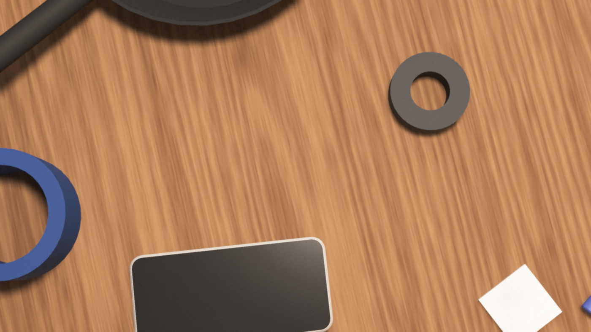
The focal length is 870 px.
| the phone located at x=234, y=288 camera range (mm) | 698 |
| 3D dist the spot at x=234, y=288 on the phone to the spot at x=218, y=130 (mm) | 130 |
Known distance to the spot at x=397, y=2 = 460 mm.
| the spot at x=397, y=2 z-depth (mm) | 460 |
